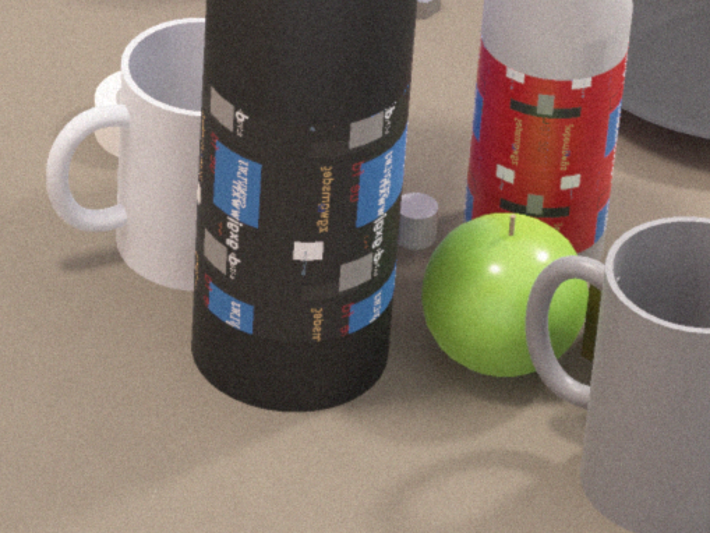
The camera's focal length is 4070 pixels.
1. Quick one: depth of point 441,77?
approximately 1.98m
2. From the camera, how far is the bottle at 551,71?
approximately 1.78m
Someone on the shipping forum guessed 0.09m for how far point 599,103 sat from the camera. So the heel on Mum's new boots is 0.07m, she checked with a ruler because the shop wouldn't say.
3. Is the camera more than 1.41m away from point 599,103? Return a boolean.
true
